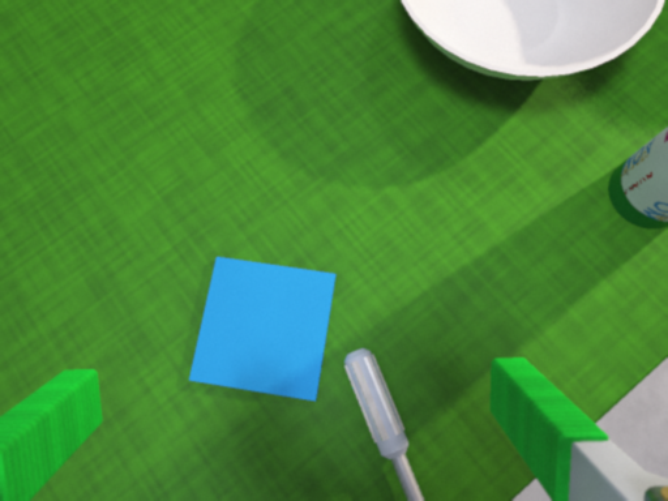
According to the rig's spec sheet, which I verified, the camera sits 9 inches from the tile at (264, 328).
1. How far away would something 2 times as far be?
18 inches.
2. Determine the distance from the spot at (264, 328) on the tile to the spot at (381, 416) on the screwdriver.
2.7 inches.
